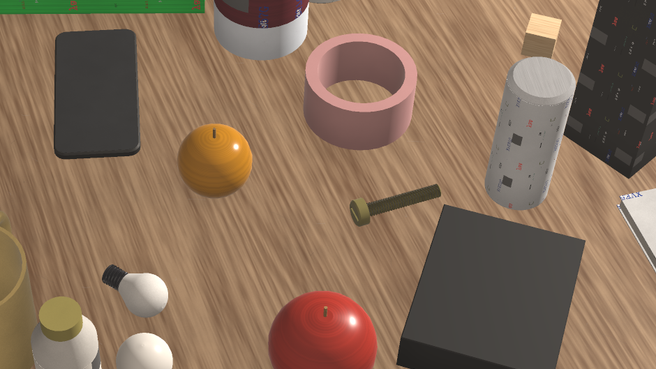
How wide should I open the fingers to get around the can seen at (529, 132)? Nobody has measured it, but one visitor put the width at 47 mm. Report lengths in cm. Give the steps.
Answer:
Distance from the camera: about 112.3 cm
Edges: (496, 124), (560, 141)
Size in the image = sqrt((560 - 496)^2 + (141 - 124)^2) = 66 px
Focal length: about 1410 px
Actual size = distance from the camera * size in the image / focal length = 112.3 * 66 / 1410 = 5.3 cm
